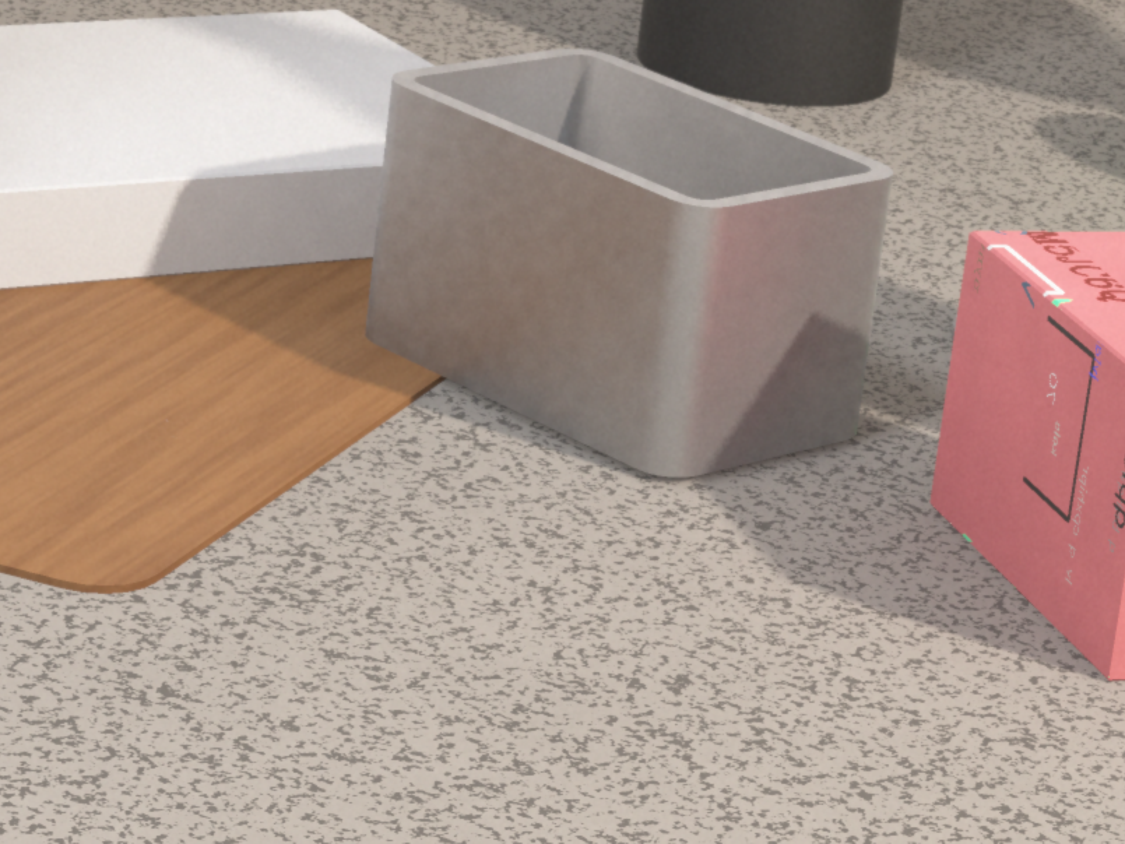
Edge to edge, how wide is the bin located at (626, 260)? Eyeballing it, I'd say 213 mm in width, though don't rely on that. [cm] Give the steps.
Distance from the camera ~ 122.6 cm
Opposite edges: (376, 228), (875, 297)
Size in pixels = sqrt((875 - 376)**2 + (297 - 228)**2) = 504 px
Focal length ~ 4610 px
Real size = distance from the camera * size in pixels / focal length = 122.6 * 504 / 4610 = 13.4 cm
